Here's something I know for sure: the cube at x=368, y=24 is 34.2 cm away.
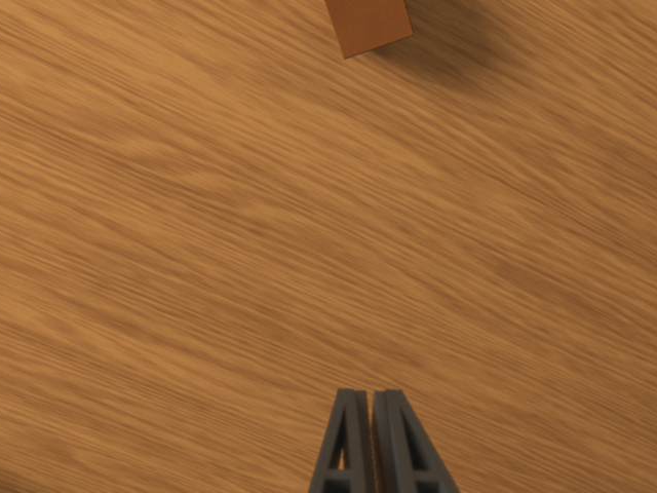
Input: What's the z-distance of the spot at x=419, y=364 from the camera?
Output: about 48.4 cm
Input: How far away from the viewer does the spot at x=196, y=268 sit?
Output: about 44.5 cm
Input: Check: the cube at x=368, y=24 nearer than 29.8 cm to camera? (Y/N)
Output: N
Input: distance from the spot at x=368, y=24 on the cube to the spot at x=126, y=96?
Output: about 13.6 cm
